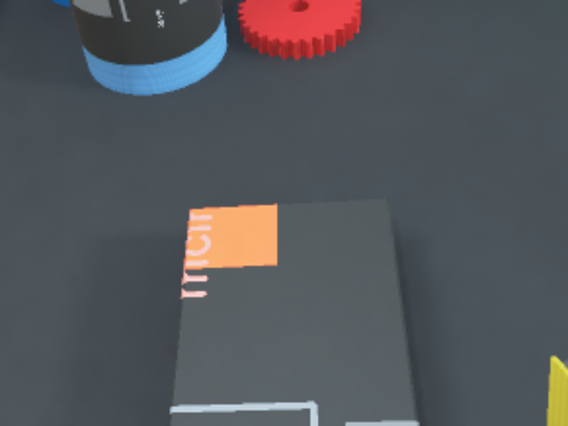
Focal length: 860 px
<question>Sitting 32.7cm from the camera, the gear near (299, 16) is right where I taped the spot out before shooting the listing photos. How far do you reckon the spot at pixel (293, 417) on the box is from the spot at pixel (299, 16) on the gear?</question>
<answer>Approximately 17.6cm</answer>
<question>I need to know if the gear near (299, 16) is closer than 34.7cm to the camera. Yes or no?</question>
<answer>Yes</answer>
